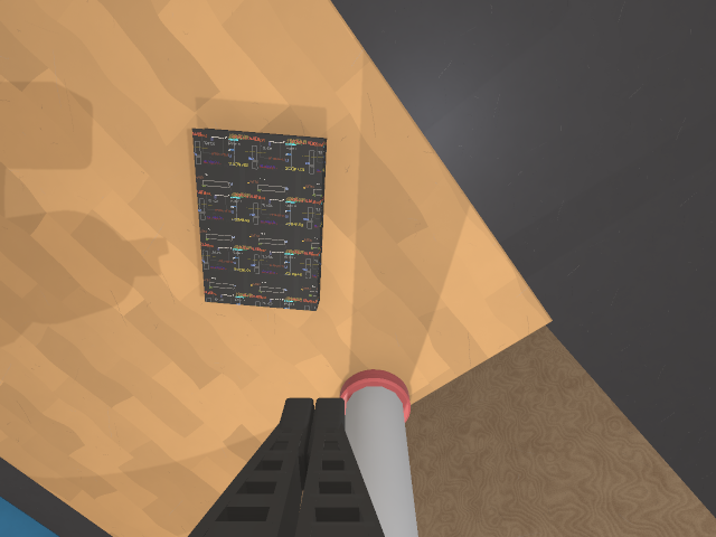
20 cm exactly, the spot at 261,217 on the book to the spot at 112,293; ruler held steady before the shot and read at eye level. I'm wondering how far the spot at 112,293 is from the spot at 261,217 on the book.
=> That's given as 20 cm.
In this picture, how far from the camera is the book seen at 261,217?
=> The camera is 34.2 cm from the book seen at 261,217.
